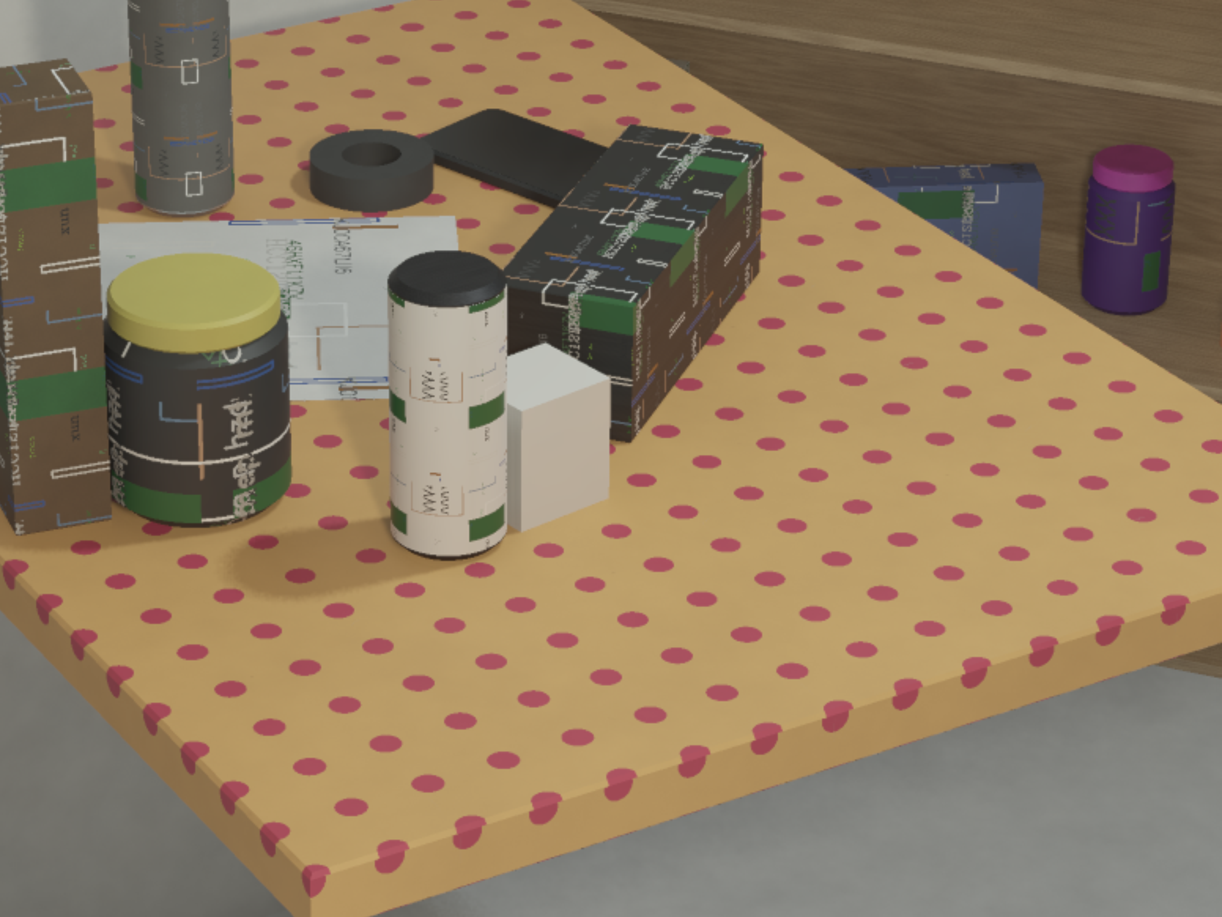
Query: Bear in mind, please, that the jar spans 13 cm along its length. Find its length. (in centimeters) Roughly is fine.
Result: 13
